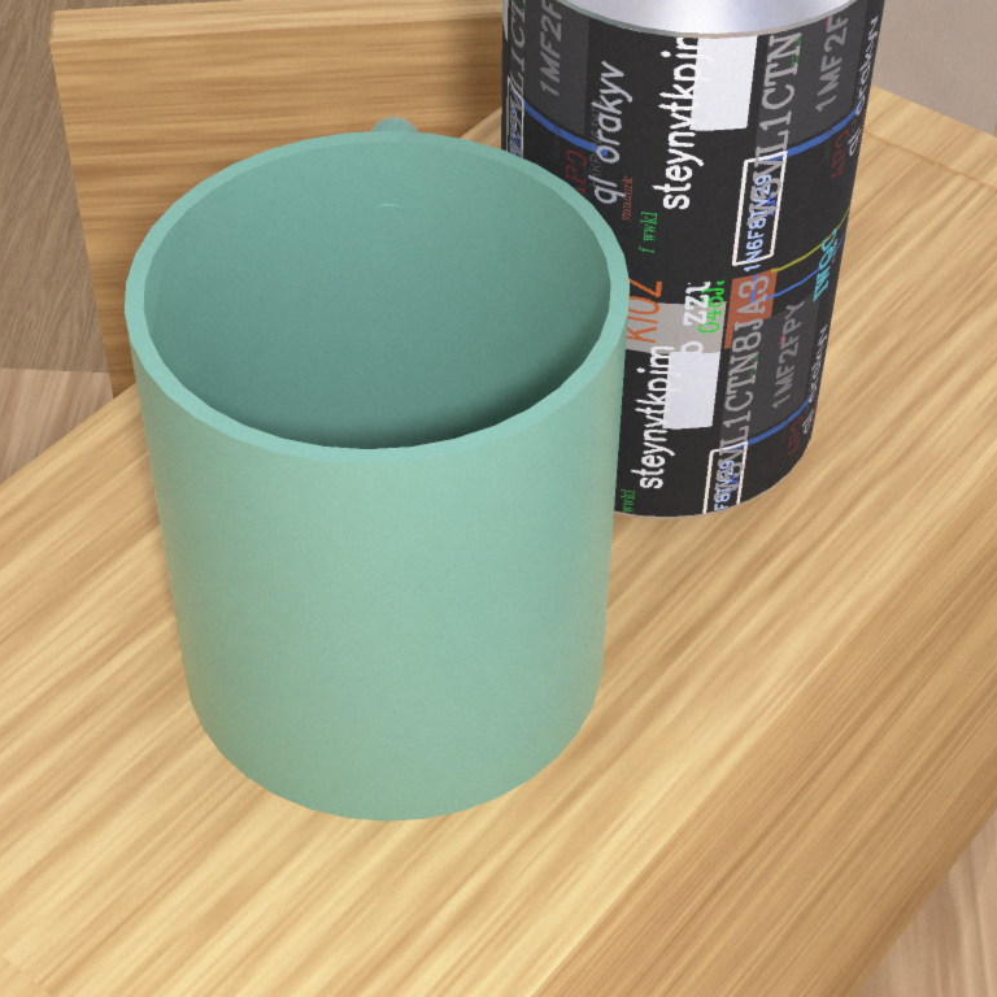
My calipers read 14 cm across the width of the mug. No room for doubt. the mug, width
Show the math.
Physical span ≈ 14.0 cm, as given
There's nothing to calculate: the width is 14.0 cm.
